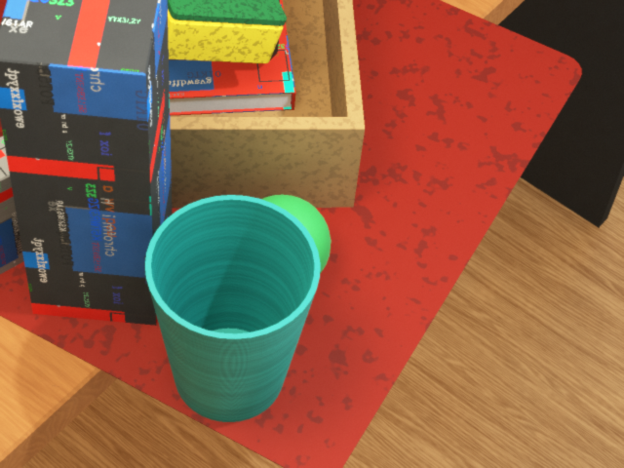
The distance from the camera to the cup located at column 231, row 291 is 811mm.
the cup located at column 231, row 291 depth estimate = 811mm
